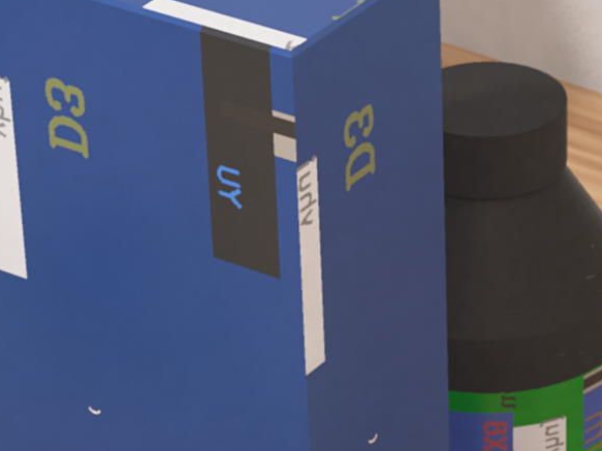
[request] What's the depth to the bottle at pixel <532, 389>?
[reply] Looks like 0.666m.
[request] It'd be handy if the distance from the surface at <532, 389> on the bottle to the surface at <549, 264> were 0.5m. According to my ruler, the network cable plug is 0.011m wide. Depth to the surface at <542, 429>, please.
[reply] Estimated at 0.671m.
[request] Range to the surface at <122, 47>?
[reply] It's roughly 0.553m from the lens.
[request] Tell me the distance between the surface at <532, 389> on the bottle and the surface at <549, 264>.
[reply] Around 0.024m, point to point.
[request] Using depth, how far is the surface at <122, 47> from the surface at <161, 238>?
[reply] My estimate is 0.033m.
